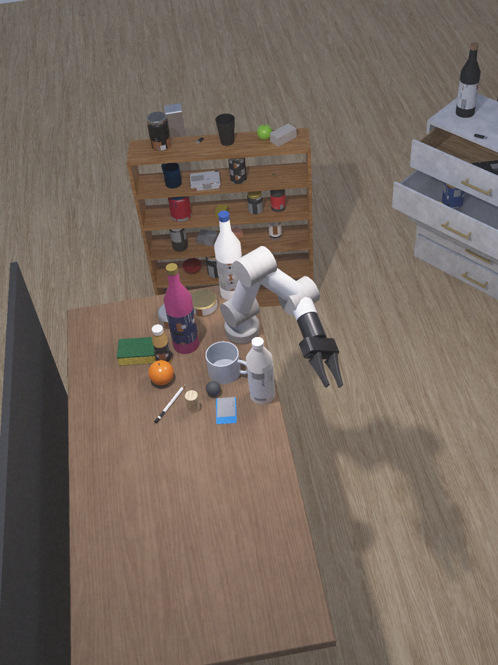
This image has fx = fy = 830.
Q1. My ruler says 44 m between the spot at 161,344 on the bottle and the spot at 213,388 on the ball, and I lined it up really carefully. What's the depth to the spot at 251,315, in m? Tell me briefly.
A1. 2.31 m or so.

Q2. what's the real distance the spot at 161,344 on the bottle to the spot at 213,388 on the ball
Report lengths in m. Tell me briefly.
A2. I think there's been a mix-up: it looks like 0.19 m, not 44 m.

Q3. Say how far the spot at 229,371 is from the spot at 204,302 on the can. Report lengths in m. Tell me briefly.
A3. 0.29 m or so.

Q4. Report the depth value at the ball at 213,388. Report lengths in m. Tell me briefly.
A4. Estimated at 2.21 m.

